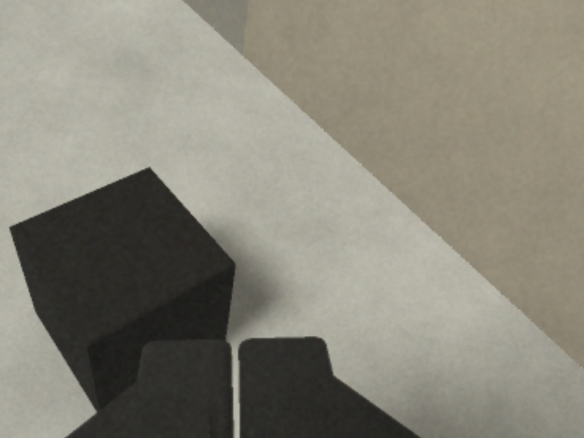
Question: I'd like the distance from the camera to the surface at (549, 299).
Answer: The distance between the lens and the surface at (549, 299) is 19.8 inches.

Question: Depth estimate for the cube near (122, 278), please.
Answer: The camera sees the cube near (122, 278) at a depth of 5.4 inches.

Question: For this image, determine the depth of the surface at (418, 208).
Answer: The range from the camera to the surface at (418, 208) is 23 inches.

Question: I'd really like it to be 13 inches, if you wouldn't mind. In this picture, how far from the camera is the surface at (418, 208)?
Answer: The surface at (418, 208) sits 23 inches from the camera.

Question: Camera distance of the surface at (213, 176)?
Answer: The distance from the camera to the surface at (213, 176) is 8.6 inches.

